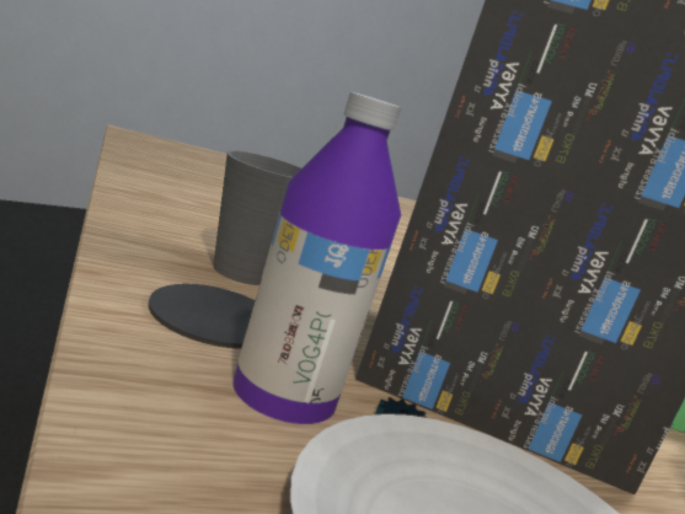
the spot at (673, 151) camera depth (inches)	15
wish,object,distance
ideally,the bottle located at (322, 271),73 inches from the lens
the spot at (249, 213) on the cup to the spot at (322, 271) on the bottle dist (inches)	8
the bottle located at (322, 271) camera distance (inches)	14
